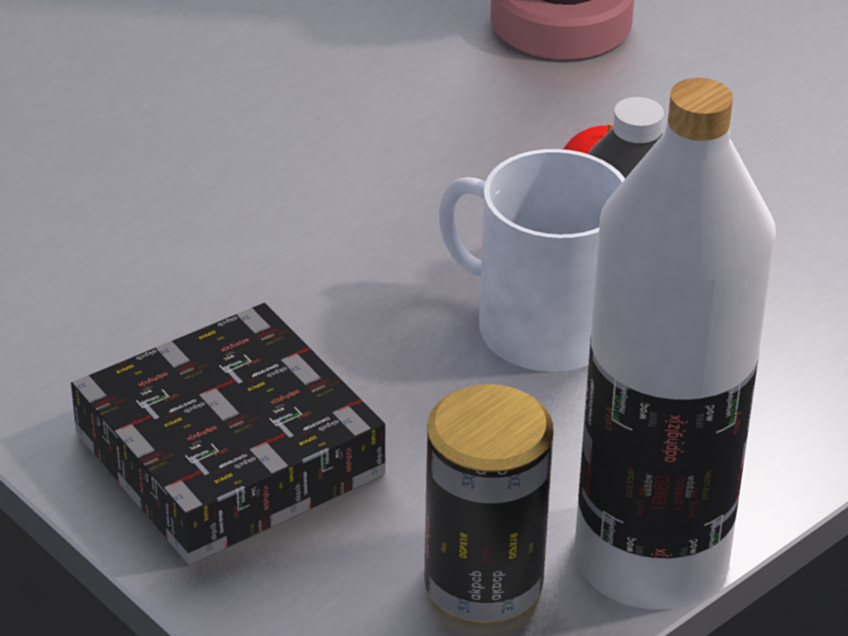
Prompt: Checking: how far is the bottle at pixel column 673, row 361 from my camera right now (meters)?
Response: 1.21

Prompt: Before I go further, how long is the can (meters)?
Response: 0.13

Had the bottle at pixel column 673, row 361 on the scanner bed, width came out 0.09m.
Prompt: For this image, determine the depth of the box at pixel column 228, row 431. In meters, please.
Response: 1.43

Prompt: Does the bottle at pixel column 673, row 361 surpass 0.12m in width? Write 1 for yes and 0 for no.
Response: 0

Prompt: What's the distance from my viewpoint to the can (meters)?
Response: 1.31

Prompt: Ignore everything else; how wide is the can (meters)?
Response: 0.07

